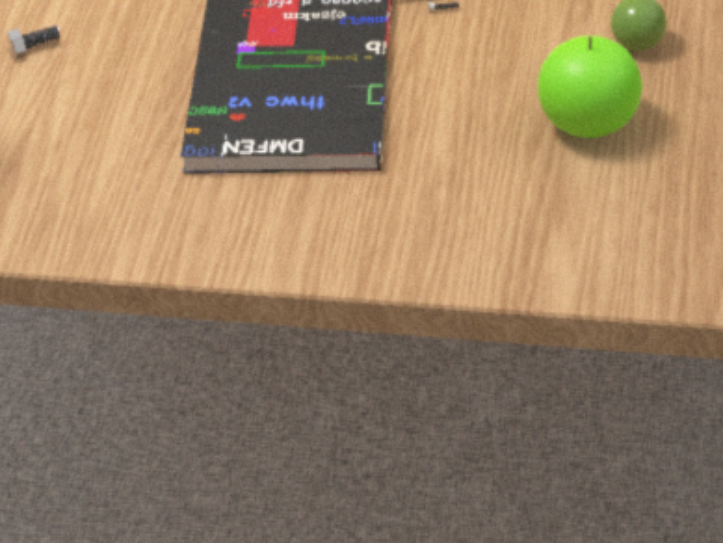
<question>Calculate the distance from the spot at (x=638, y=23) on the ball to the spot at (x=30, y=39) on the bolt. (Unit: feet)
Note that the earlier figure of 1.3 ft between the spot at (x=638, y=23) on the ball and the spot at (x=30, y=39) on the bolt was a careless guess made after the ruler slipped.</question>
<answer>Straight line: 1.4 ft.</answer>
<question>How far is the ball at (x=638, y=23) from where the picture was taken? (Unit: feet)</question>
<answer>Roughly 5.1 ft.</answer>
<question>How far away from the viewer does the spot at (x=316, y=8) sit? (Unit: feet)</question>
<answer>Maybe 5.3 ft.</answer>
